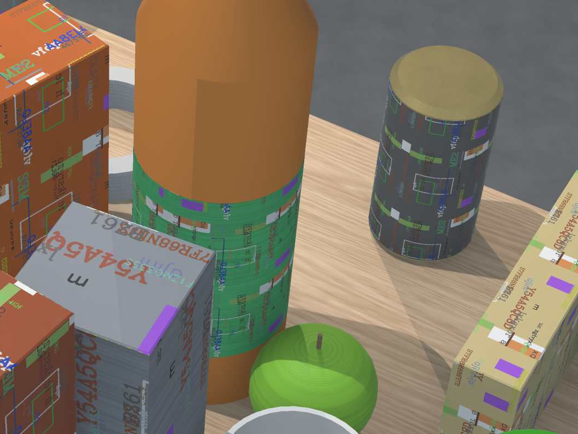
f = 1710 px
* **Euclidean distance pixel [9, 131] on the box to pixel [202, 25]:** 0.163 meters
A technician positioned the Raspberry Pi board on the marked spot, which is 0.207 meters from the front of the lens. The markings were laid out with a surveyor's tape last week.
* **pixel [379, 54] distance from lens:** 2.53 meters
